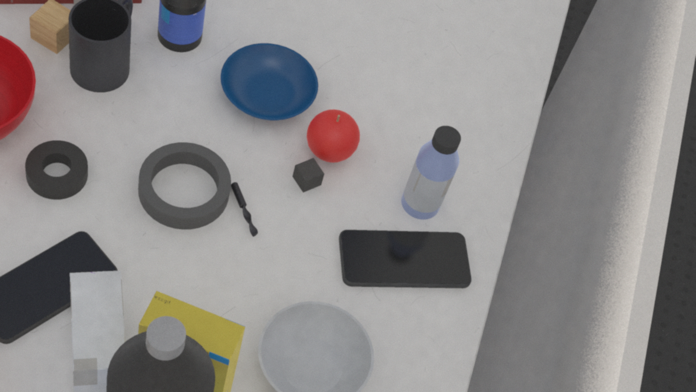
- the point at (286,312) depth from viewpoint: 4.1 ft
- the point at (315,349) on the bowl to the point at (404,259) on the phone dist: 0.5 ft
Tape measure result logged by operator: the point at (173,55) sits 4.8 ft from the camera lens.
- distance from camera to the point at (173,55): 4.8 ft
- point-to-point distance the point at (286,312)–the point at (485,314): 0.8 ft
